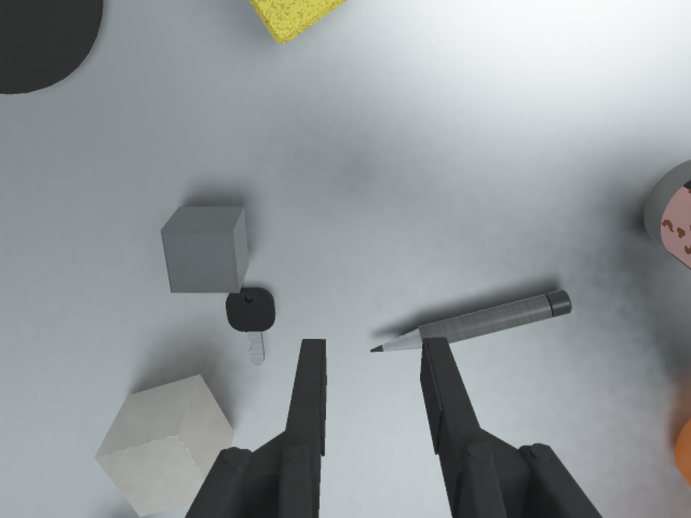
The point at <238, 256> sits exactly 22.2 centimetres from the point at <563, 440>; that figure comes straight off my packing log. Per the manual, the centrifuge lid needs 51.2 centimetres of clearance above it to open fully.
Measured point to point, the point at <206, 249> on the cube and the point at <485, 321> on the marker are 13.8 centimetres apart.
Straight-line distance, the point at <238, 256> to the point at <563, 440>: 22.2 centimetres.
